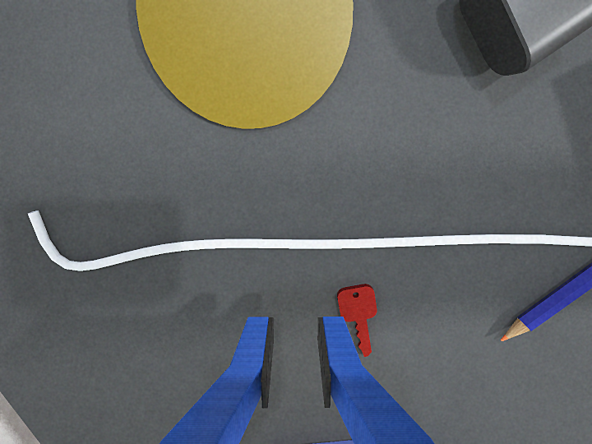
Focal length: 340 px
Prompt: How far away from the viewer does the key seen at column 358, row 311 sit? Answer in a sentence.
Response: Relative to the camera, the key seen at column 358, row 311 sits at a depth of 0.21m.

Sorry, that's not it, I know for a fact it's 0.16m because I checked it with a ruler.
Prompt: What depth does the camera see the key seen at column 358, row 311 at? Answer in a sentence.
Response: Relative to the camera, the key seen at column 358, row 311 sits at a depth of 0.16m.

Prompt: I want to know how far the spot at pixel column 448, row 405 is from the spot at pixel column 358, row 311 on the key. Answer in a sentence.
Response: The direct distance between the spot at pixel column 358, row 311 on the key and the spot at pixel column 448, row 405 works out to 0.08m.

